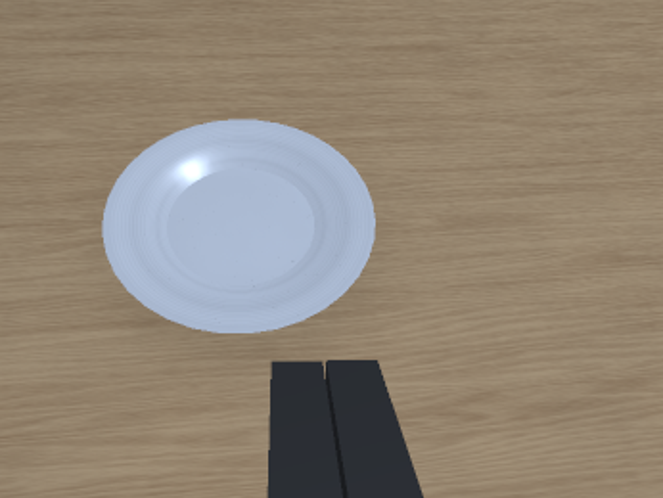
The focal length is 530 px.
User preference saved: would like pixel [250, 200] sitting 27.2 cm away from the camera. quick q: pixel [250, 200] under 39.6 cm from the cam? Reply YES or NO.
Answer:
YES
